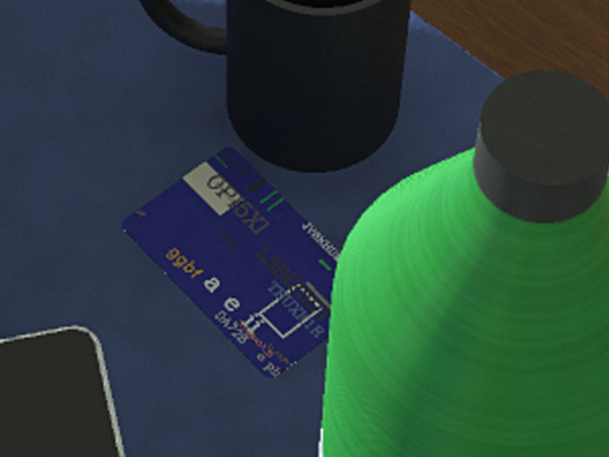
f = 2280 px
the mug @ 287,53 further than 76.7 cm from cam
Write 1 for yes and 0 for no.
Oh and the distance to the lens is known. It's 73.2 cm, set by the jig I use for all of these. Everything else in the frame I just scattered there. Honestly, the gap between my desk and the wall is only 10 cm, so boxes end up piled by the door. 0.
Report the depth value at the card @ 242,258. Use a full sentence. The depth of the card @ 242,258 is 77 cm.
